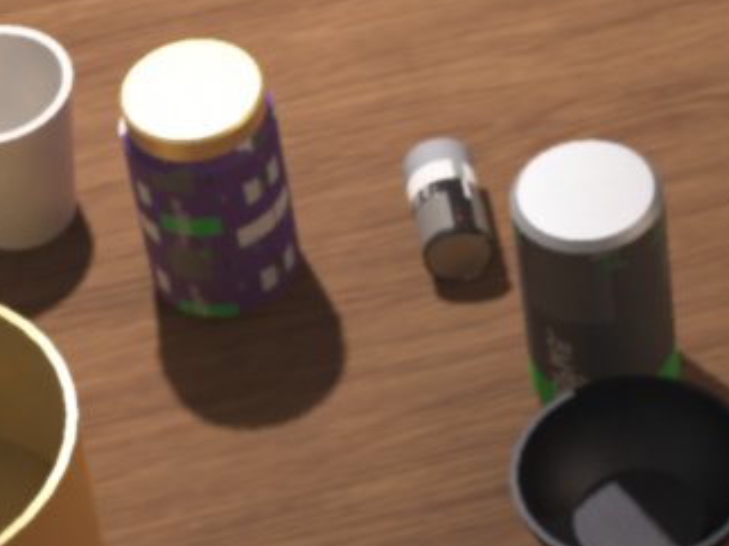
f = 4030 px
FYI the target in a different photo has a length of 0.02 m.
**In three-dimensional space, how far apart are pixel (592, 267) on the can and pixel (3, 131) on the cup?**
0.35 m

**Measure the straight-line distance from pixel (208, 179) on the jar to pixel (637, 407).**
0.22 m

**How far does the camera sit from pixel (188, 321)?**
1.86 m

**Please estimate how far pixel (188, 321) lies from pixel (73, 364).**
0.06 m

